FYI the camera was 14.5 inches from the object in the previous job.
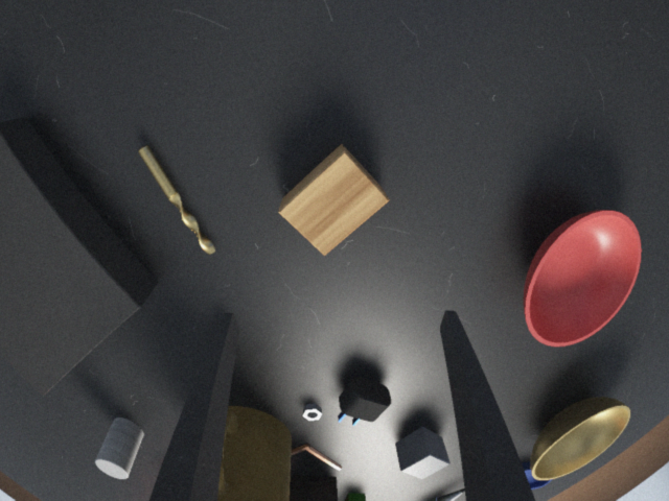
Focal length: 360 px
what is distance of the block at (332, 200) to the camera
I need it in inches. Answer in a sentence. I'd estimate 6.7 inches.
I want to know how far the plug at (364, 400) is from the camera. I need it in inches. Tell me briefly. 9.1 inches or so.
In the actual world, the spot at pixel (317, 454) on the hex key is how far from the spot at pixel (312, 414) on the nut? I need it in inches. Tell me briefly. approx 2.3 inches
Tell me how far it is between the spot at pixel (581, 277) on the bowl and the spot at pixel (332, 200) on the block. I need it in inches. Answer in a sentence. I get 7.6 inches.
